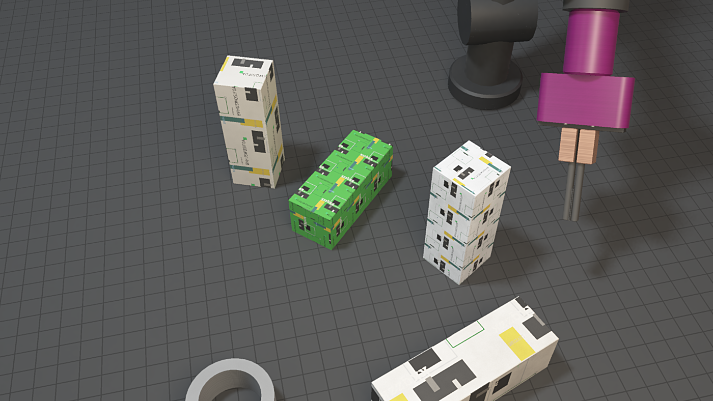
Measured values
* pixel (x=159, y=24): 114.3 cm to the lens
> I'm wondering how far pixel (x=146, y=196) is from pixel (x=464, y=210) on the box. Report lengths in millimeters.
about 423 mm
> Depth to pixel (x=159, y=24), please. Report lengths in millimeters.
1143 mm
